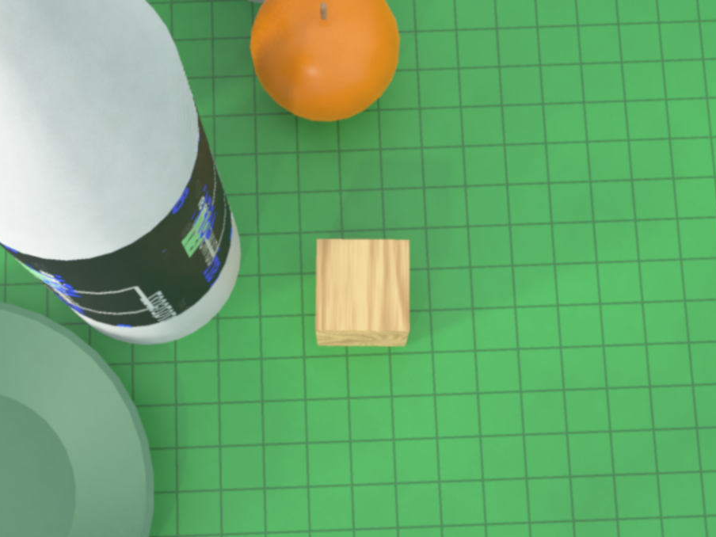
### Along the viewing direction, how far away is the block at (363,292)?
Approx. 0.48 meters

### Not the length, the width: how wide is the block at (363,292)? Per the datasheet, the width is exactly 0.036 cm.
That 0.036 cm doesn't fit this picture. I'd estimate 0.036 meters.

